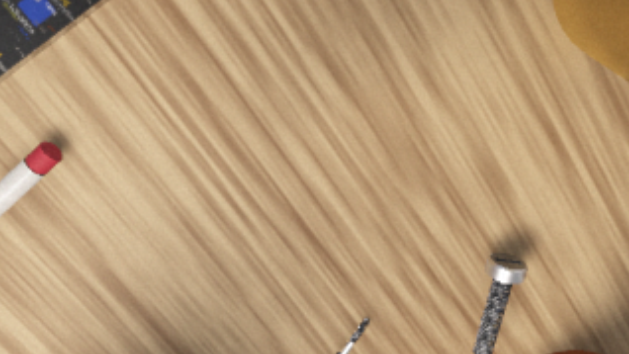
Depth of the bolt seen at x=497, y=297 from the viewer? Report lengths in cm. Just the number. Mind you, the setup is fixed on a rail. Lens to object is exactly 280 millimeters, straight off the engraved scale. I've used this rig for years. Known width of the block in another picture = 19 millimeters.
28
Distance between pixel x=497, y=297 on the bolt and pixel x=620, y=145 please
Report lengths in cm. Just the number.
9.1
